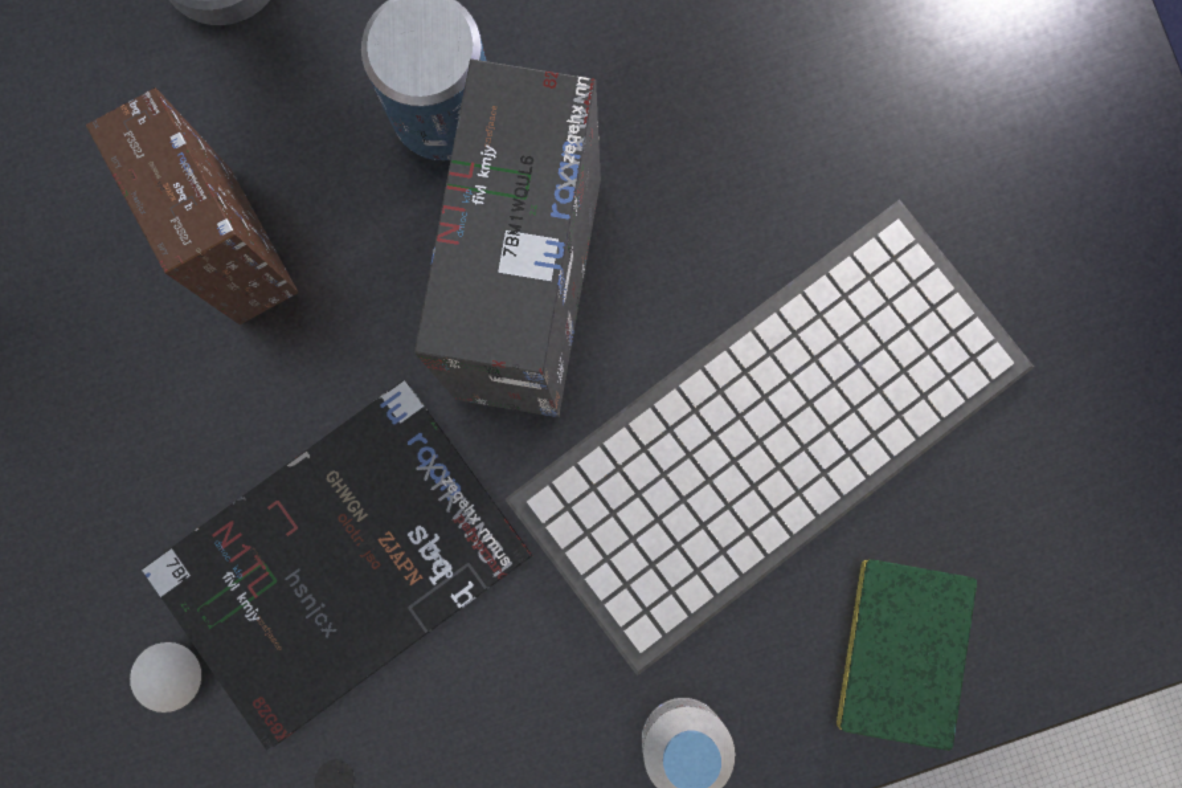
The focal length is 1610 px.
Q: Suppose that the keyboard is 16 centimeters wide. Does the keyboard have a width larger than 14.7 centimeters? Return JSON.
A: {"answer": true}
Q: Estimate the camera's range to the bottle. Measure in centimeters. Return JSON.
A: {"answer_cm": 102.7}
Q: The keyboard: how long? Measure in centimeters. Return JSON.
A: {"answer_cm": 37.1}
